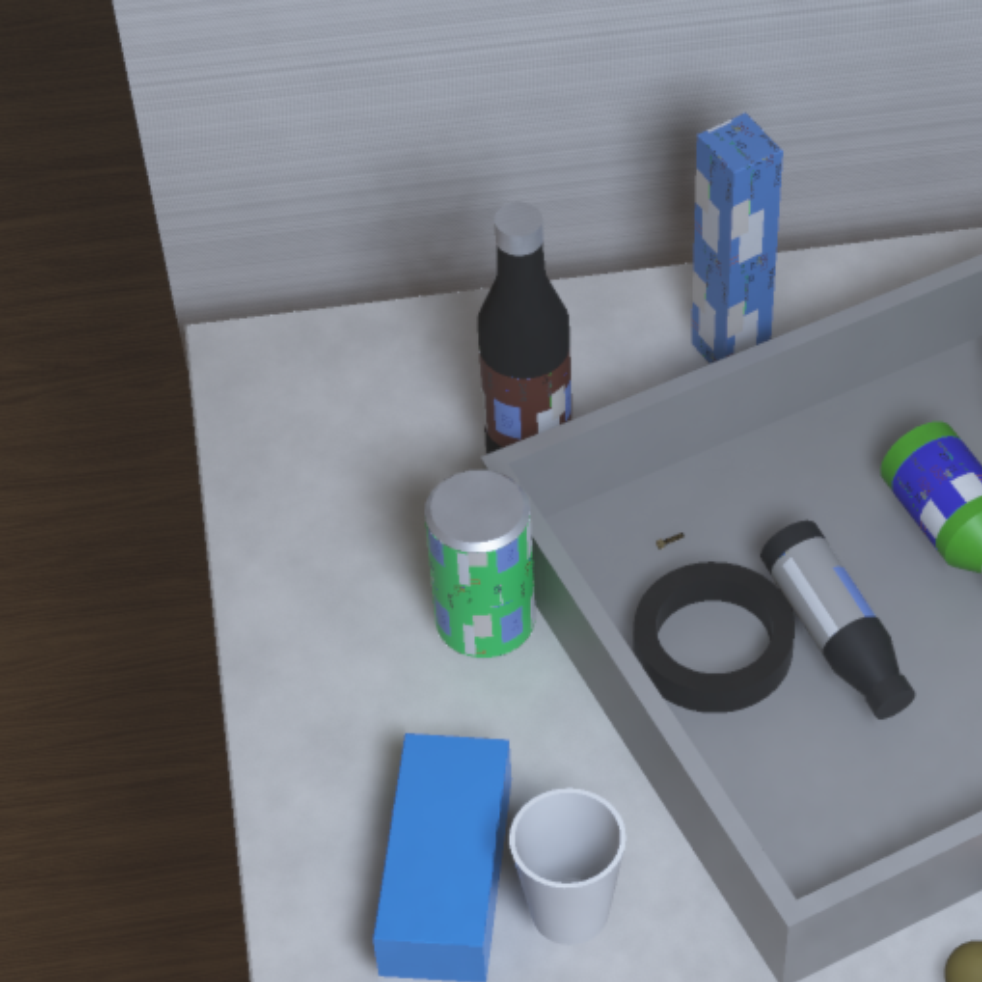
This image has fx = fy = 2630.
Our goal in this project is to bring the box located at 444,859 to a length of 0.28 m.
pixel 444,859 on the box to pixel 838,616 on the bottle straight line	0.3 m
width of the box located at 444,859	0.07 m
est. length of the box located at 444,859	0.15 m
